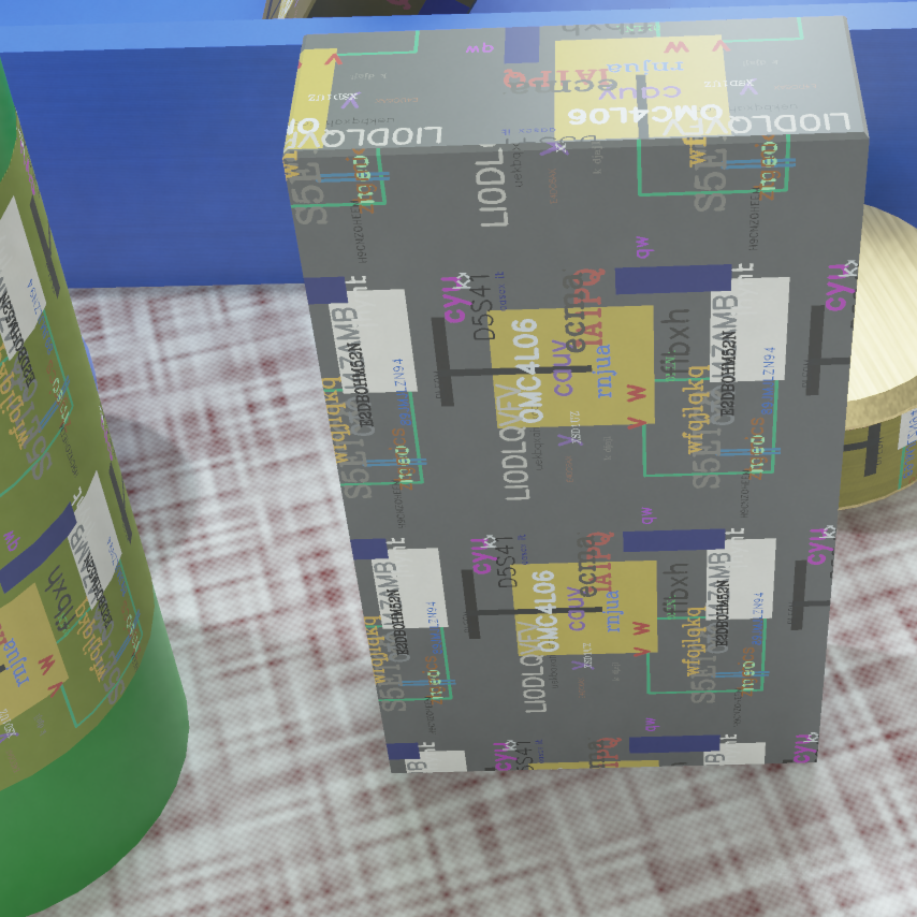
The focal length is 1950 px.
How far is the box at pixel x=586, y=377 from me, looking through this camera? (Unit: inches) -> 13 inches
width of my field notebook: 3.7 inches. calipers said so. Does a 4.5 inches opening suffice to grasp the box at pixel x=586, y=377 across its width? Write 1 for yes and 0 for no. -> 1
